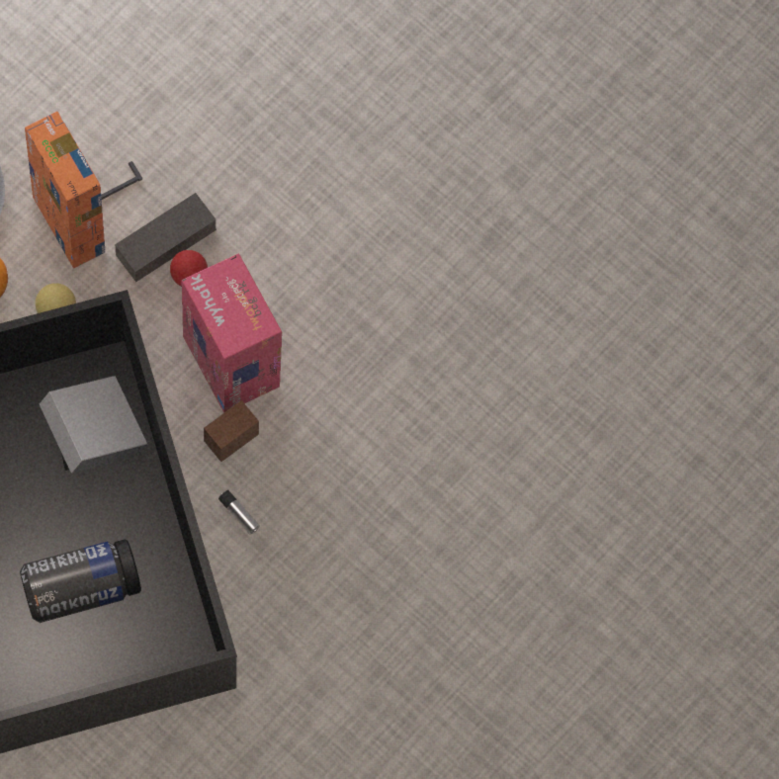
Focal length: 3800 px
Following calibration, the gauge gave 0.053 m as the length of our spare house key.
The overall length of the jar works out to 0.11 m.
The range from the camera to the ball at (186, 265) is 3.95 m.
